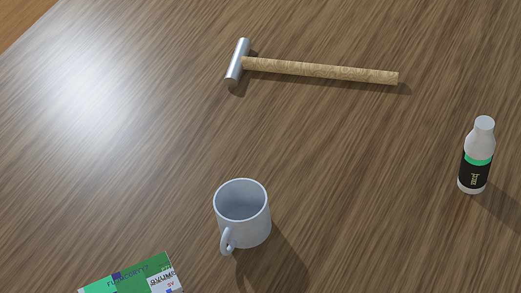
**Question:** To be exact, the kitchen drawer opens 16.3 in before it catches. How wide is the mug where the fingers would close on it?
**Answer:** 3.1 in

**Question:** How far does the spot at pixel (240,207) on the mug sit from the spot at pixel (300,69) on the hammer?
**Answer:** 12.4 in

